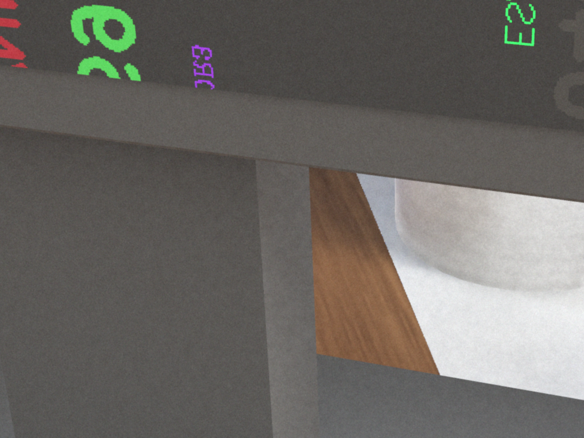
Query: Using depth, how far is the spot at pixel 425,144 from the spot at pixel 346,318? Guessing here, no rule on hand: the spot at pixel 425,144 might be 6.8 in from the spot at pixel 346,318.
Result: It's about 6.9 in.
